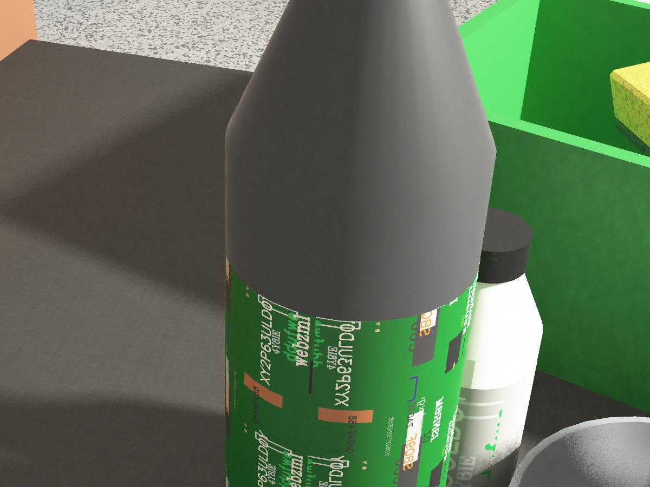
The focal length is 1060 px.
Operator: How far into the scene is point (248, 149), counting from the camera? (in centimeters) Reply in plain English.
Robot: It's 27.9 cm away.
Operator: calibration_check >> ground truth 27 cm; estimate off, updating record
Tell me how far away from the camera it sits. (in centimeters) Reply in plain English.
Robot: Based on your figure, 27 cm.
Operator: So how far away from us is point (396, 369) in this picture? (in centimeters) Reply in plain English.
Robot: The camera is 28.8 cm from point (396, 369).
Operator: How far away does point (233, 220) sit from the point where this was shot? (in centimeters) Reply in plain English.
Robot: That's 28.5 cm.
